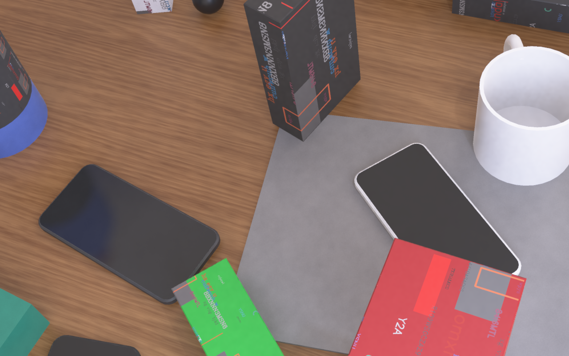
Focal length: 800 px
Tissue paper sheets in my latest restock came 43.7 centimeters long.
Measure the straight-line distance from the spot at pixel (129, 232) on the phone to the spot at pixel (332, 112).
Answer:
about 21.8 centimeters
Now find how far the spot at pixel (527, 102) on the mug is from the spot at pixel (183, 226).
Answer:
about 32.6 centimeters
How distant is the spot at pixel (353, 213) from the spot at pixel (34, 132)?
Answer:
about 32.5 centimeters
